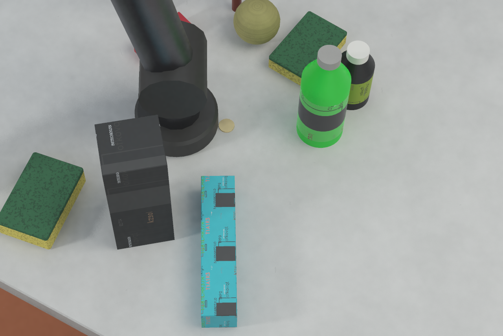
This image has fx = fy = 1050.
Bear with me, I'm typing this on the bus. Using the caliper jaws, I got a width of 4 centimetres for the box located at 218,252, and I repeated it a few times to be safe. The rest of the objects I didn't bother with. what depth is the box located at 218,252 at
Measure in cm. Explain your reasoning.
True size ≈ 4.0 cm (given)
Endpoints: (201, 251), (235, 251)
Apparent size = 235 - 201 = 34 px
Distance = focal length × true size / apparent size = 1050 × 4.0 / 34 = 123.5 cm
